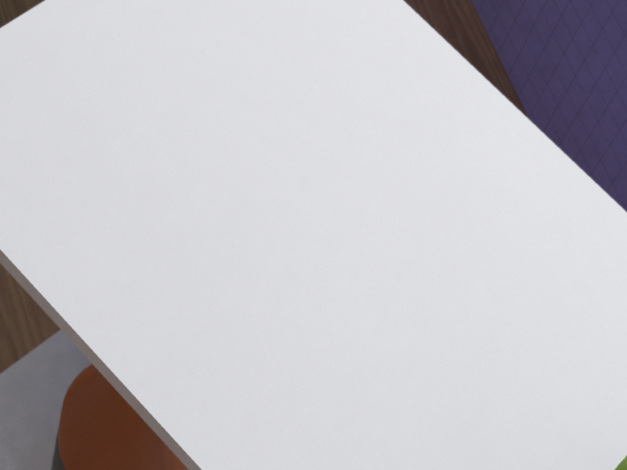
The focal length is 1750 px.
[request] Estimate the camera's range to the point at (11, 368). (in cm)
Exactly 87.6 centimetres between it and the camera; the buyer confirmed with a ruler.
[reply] Depth: 87.6 centimetres.
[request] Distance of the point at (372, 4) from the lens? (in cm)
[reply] That's 63.3 centimetres.
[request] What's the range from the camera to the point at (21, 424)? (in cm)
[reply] 86.3 centimetres from the camera.
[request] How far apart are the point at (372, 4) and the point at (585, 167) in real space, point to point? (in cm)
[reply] I get 36.6 centimetres.
